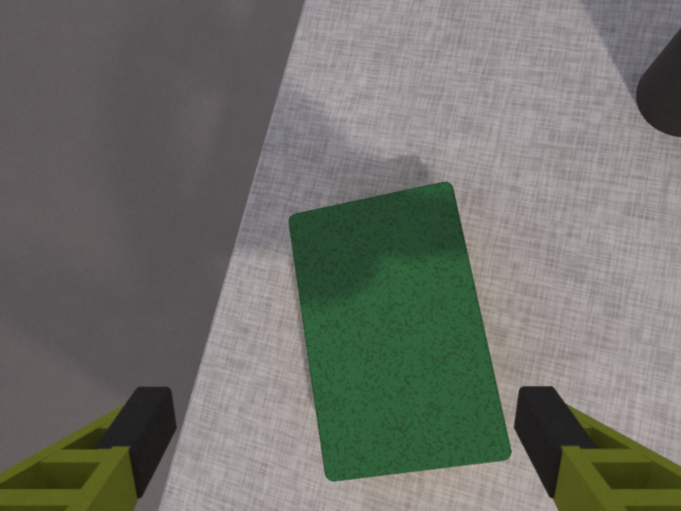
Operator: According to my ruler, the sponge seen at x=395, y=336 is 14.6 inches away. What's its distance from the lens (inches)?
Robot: 14.6 inches
